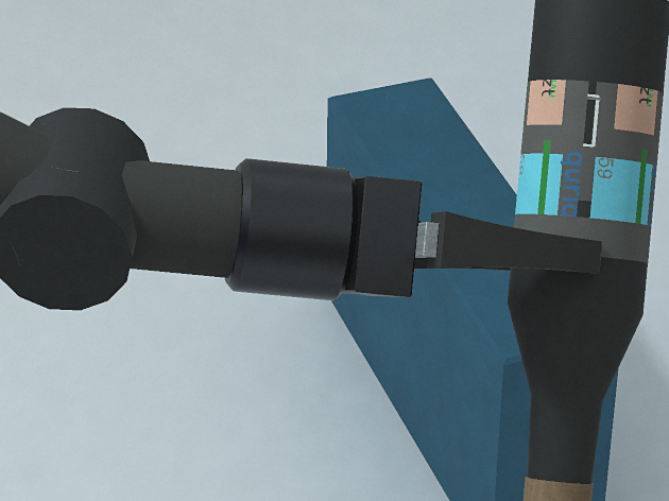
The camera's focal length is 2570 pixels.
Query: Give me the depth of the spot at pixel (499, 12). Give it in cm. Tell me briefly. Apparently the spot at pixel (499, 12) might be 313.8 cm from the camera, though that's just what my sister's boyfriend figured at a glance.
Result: 331.6 cm from the camera.
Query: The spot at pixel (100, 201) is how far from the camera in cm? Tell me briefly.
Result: Maybe 106.3 cm.
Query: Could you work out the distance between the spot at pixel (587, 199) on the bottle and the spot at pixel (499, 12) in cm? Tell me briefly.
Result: Roughly 222.6 cm in a straight line.
